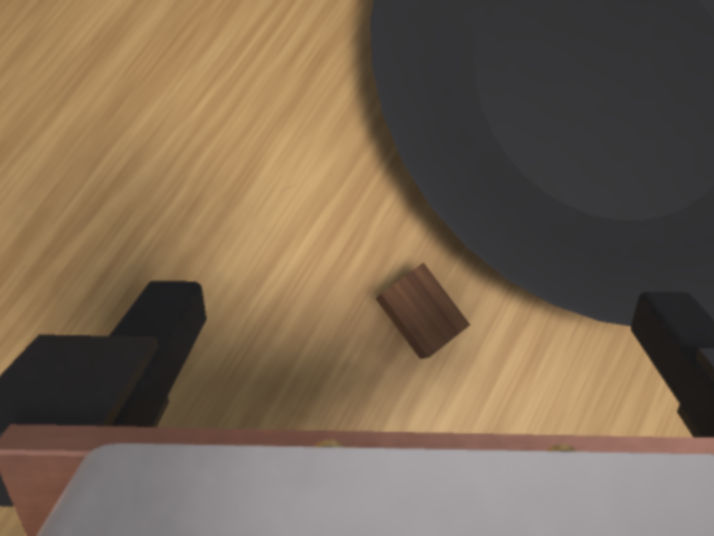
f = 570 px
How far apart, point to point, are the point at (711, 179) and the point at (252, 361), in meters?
0.245 metres
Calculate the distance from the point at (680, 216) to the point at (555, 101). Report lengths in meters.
0.085 metres
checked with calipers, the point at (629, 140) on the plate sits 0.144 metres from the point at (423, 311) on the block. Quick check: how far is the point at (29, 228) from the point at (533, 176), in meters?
0.225 metres
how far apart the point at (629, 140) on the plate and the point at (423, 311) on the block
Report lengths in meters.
0.144 metres
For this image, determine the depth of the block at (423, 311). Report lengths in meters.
0.239 metres
